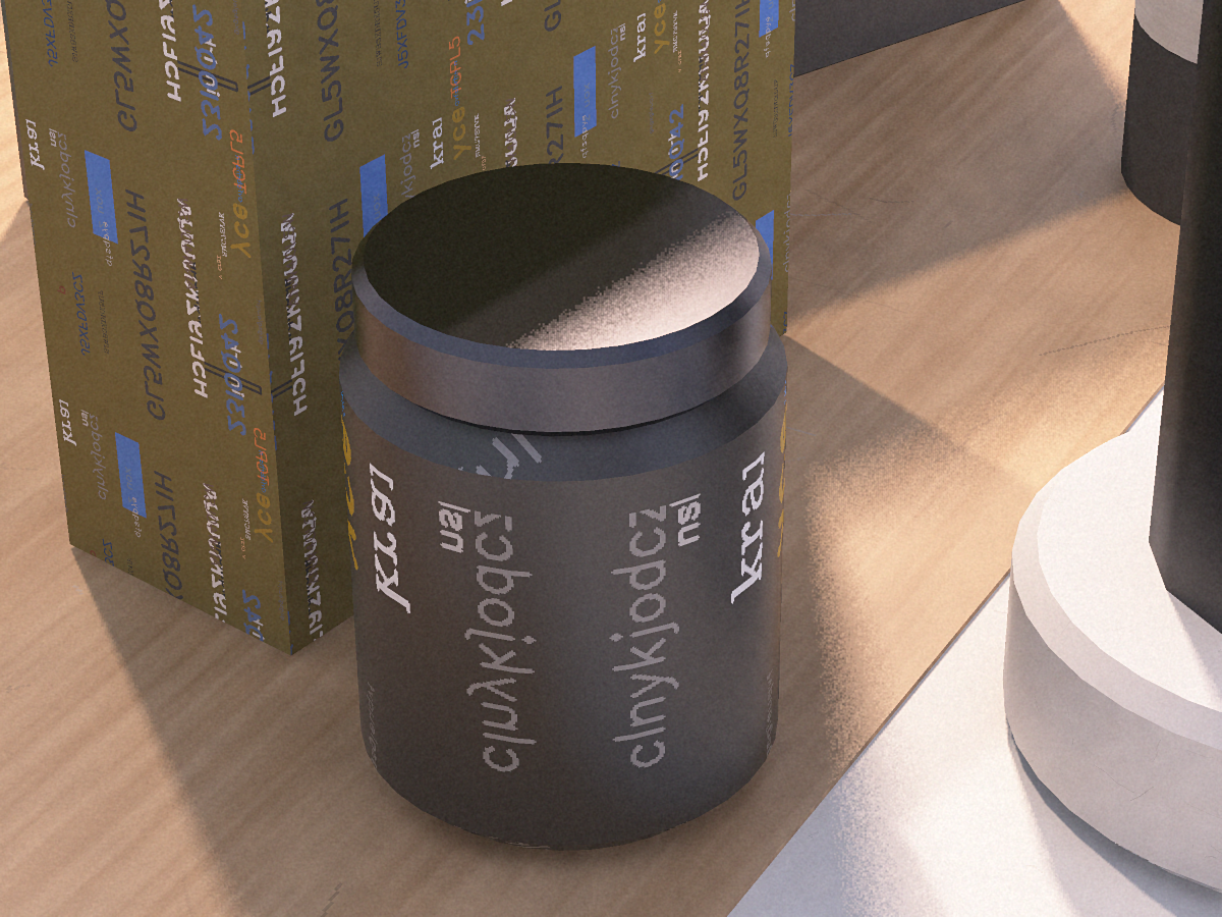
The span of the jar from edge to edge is 7 cm.
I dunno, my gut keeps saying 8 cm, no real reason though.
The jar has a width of 7 cm.
